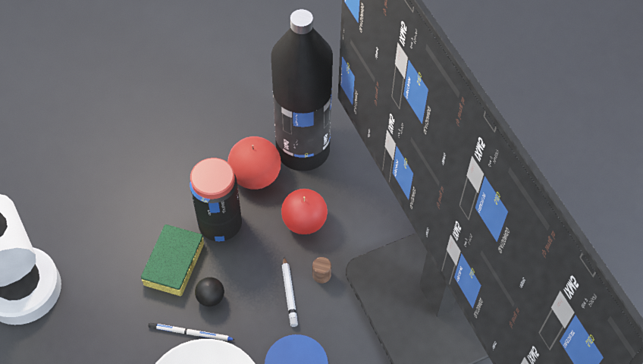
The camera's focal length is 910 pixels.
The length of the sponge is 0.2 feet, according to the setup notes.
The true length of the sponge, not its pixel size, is 0.2 feet.
